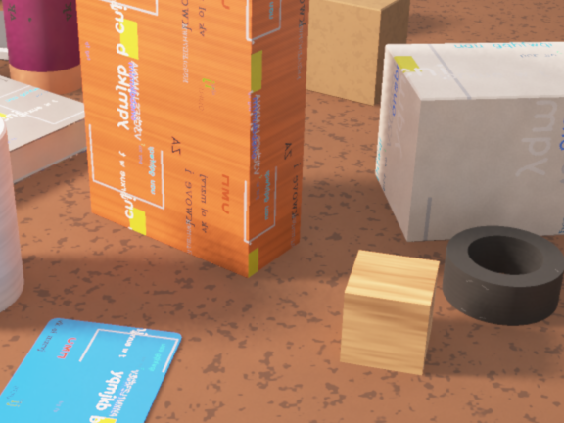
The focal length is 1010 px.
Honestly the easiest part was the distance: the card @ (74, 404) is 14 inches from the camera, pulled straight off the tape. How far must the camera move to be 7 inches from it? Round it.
7 inches

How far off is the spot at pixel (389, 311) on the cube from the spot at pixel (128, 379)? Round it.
Approximately 4 inches

